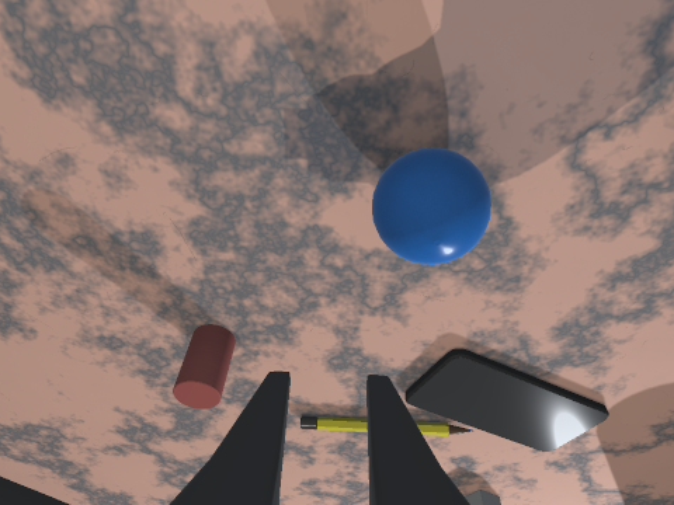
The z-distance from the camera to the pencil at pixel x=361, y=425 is 15.6 inches.
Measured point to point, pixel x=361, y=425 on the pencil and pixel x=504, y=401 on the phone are 4.6 inches apart.
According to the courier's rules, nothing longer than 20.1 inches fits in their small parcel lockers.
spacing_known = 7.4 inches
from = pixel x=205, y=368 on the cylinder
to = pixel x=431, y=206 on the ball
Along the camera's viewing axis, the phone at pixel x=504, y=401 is 14.3 inches out.
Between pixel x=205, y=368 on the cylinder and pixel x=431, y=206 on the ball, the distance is 7.4 inches.
